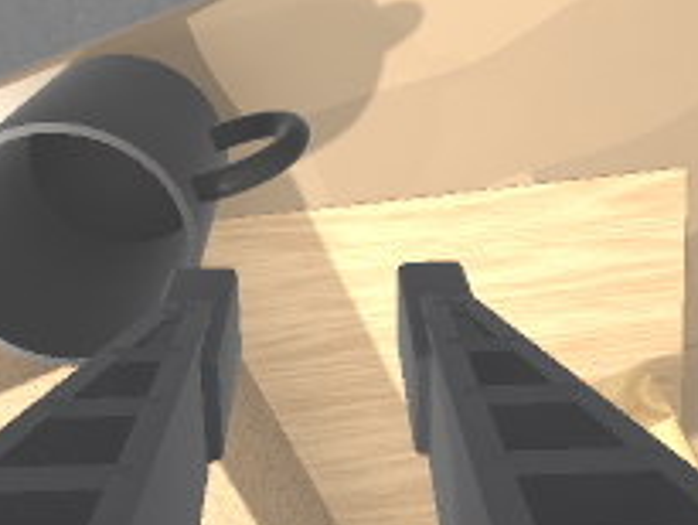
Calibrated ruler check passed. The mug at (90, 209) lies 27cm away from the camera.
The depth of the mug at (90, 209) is 27cm.
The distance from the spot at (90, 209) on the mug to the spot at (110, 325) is 5.5cm.
